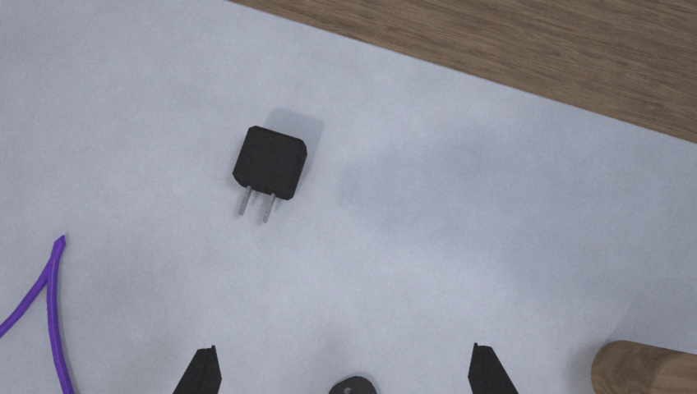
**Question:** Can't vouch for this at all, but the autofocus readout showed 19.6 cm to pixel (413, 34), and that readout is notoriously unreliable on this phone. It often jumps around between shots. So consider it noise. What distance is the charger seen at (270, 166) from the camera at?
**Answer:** 21.7 cm

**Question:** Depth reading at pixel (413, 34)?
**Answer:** 126.6 cm

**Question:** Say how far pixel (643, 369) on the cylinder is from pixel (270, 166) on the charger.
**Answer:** 19.3 cm

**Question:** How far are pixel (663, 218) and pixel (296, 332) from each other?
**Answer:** 21.2 cm

